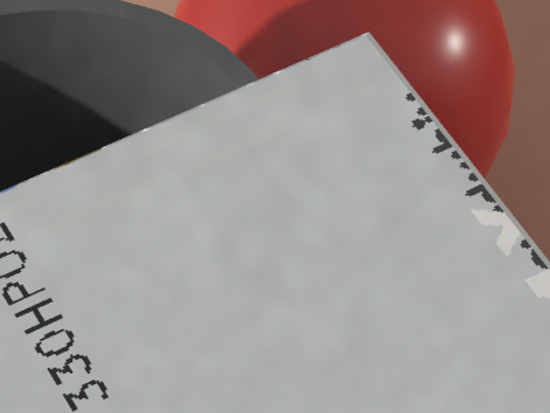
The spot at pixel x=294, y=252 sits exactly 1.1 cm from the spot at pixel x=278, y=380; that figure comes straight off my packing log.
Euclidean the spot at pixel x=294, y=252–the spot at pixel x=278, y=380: 1.1 cm.
